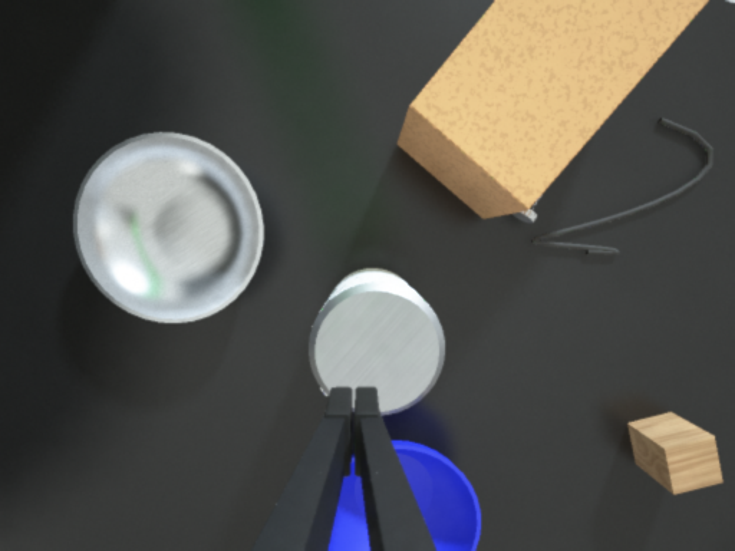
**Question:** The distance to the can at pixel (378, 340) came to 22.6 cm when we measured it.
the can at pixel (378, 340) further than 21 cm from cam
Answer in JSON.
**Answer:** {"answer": true}

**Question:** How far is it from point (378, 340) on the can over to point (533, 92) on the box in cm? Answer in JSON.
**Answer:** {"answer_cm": 20}

